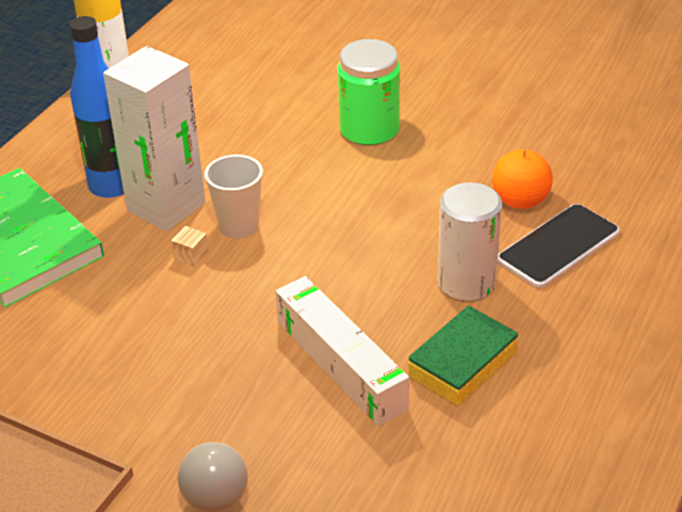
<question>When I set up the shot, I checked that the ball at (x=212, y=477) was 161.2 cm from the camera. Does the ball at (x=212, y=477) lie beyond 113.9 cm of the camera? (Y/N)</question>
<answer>Y</answer>
